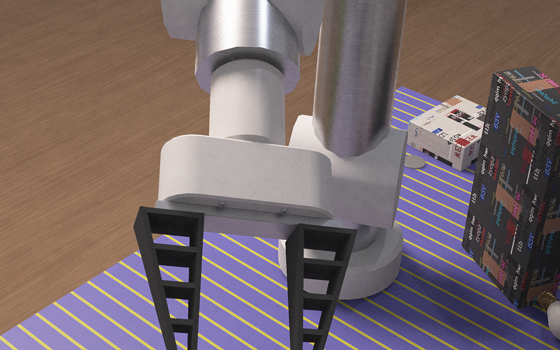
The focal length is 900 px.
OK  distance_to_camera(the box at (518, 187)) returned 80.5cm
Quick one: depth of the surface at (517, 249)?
82.5cm
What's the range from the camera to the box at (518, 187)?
80.5cm
